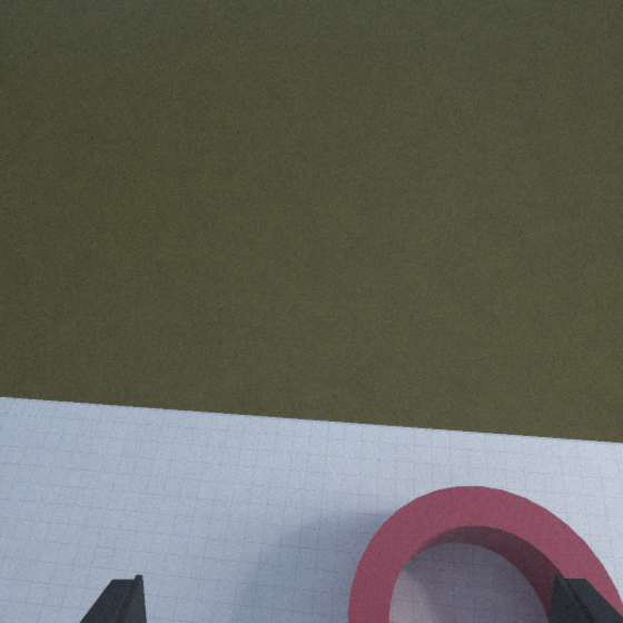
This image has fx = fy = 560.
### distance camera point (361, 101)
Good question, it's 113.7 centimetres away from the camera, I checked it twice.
113.7 centimetres

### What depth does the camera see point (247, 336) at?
87.9 centimetres

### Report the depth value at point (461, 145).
105.6 centimetres

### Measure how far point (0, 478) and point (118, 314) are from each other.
70.2 centimetres

